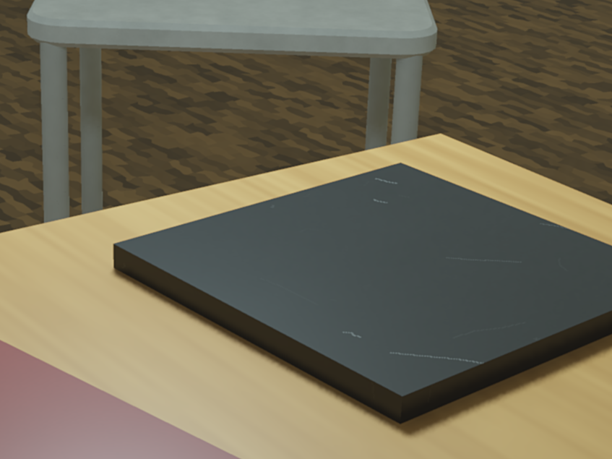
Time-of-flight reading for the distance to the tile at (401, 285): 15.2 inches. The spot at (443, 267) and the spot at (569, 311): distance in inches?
1.4
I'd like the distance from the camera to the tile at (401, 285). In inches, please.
15.2
